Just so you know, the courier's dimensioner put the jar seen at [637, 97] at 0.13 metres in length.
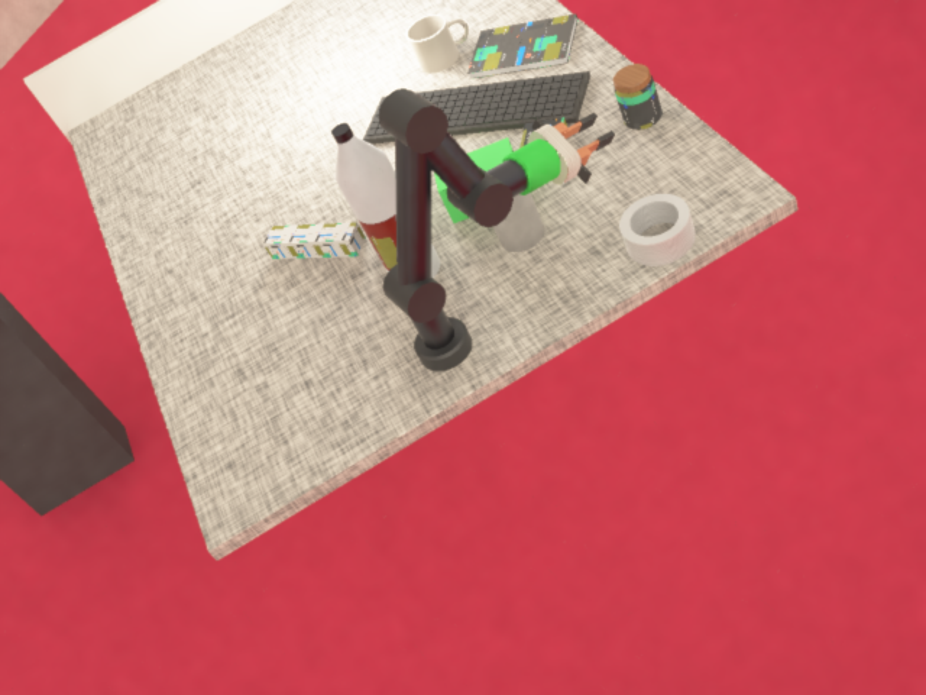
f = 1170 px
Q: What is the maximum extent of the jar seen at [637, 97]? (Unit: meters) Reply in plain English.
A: Along its longest axis, the jar seen at [637, 97] measures 0.13m.
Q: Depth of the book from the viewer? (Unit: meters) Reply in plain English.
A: The book sits 2.7m from the camera.
